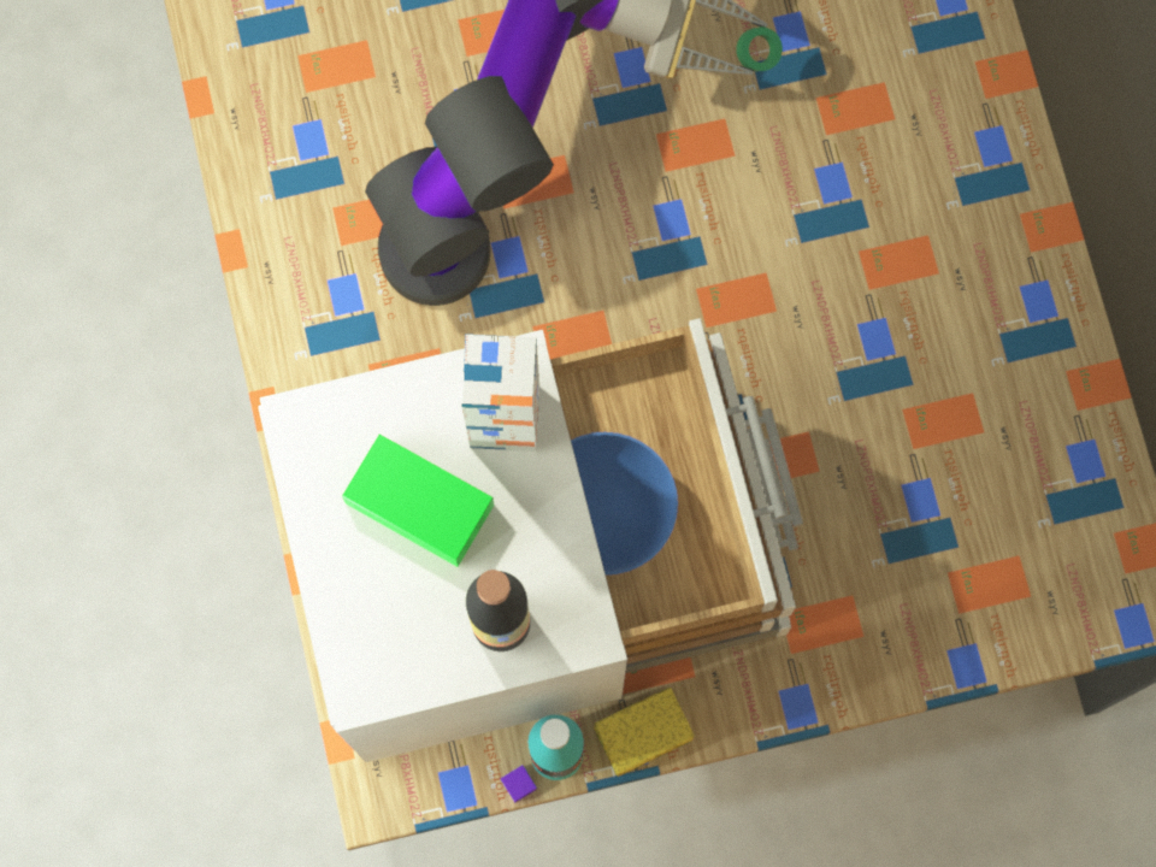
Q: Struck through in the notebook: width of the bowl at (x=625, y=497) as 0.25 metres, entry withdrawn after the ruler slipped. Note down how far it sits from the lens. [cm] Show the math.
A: Physical span ≈ 9.8 cm
Edges: (588, 507), (675, 485)
Span in the image = √((675 − 588)² + (507 − 485)²) = 90 px
Focal length ≈ 2410 px
Depth = focal length × physical span / span in the image = 2410 × 9.8 / 90 = 262.4 cm
